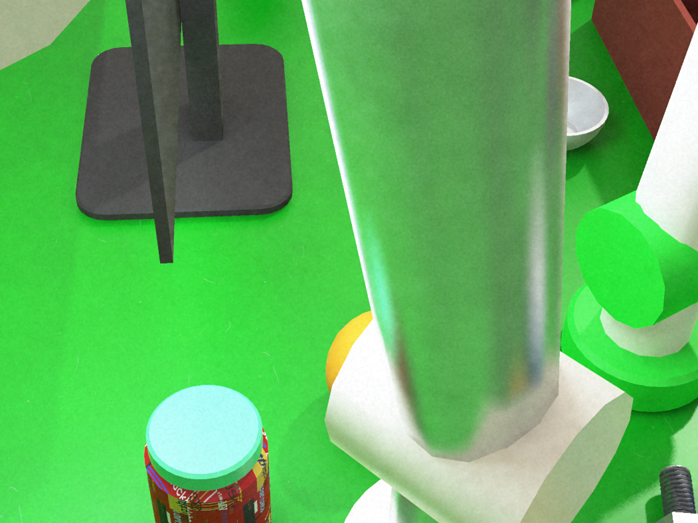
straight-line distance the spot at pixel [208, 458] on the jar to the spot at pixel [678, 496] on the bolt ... 294 mm
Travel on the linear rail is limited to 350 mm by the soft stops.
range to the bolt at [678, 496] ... 710 mm
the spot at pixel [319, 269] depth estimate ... 872 mm
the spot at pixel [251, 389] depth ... 791 mm
